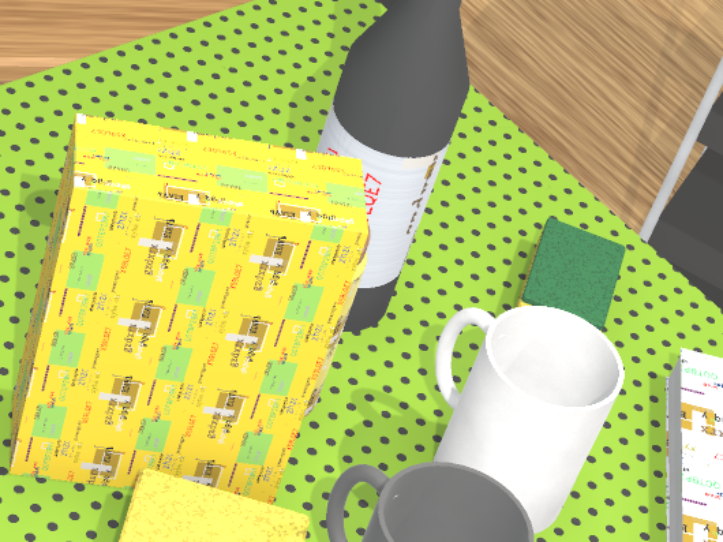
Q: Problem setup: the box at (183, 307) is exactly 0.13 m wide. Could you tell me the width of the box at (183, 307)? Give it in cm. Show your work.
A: Real size ~ 13.0 cm (as stated)
There's nothing to calculate: the width is 13.0 cm.
